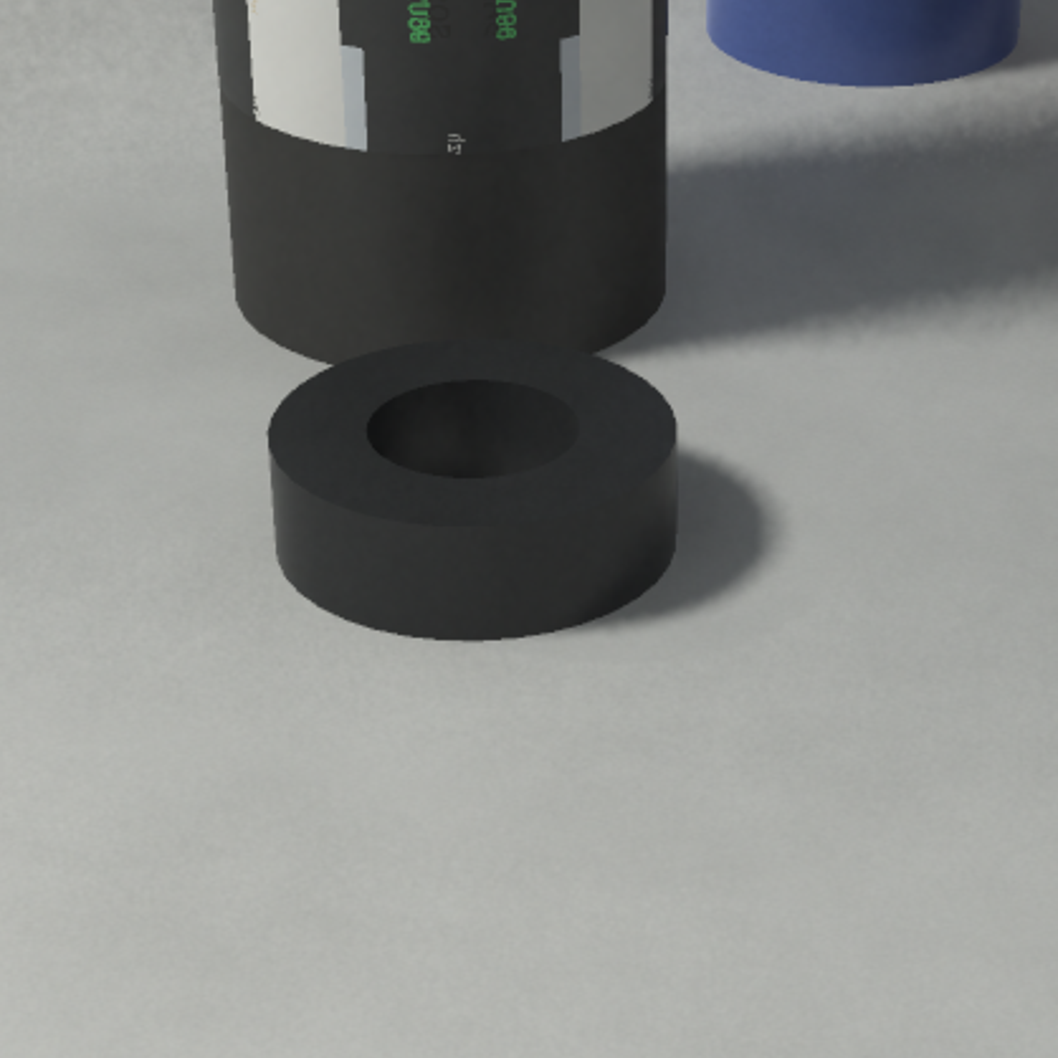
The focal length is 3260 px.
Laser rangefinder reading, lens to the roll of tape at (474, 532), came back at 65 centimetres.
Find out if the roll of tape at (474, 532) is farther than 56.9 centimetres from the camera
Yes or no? Yes
